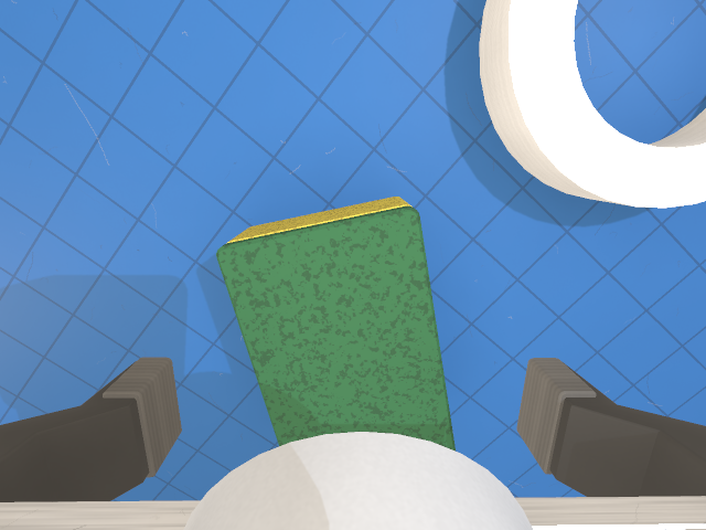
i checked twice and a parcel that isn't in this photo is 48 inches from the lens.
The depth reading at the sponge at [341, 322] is 5 inches.
